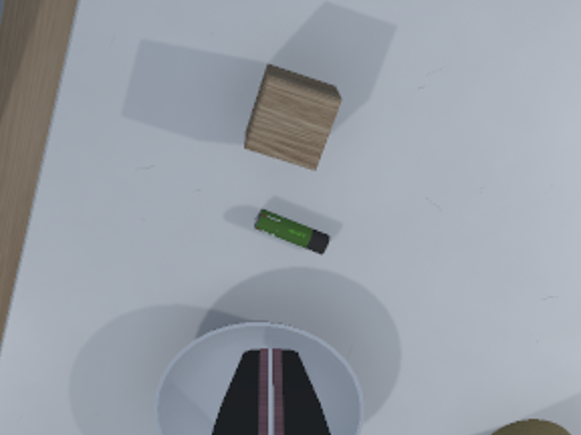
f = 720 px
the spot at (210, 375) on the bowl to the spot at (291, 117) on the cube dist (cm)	21.4
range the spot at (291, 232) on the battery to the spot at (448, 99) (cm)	13.1
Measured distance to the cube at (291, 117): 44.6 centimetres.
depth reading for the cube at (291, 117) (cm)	44.6
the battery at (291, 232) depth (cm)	50.9
